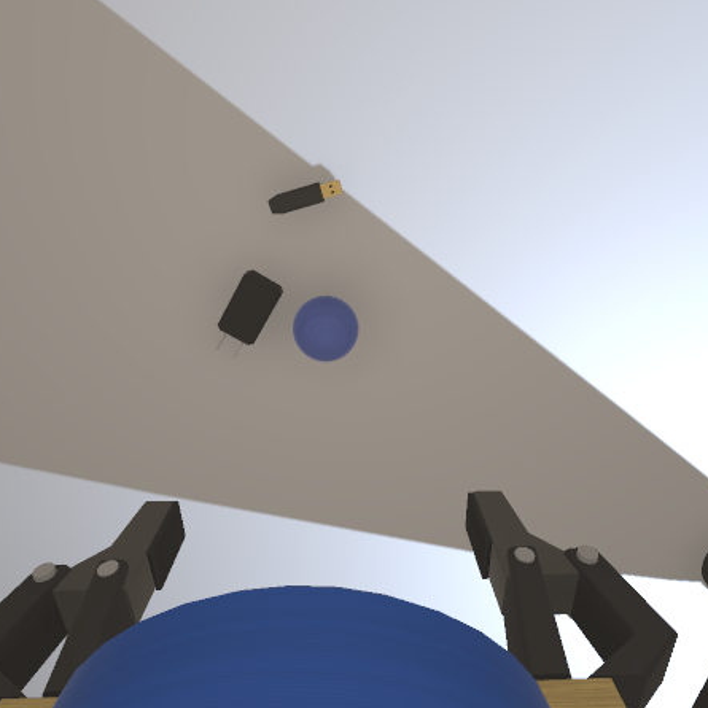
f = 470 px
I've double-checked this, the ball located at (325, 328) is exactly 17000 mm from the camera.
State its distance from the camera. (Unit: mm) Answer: It looks closer to 284 mm, so I'd double-check that 17000 mm.
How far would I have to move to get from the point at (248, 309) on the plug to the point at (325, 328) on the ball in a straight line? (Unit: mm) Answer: 55 mm.
